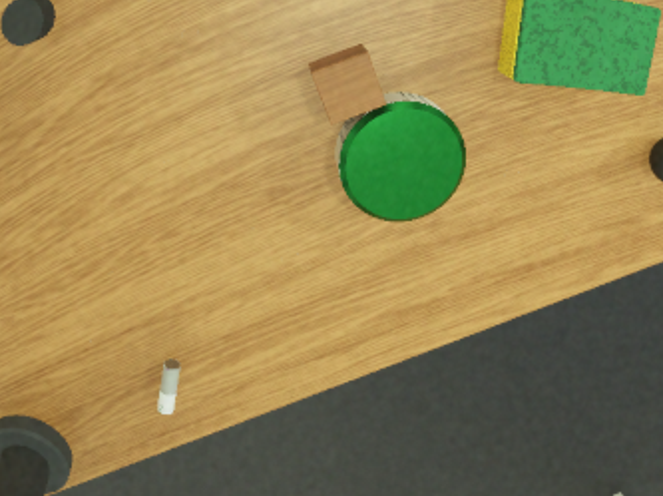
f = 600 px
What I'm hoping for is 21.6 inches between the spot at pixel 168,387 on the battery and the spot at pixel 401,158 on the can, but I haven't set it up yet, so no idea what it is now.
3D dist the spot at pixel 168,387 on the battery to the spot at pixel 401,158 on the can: 10.4 inches
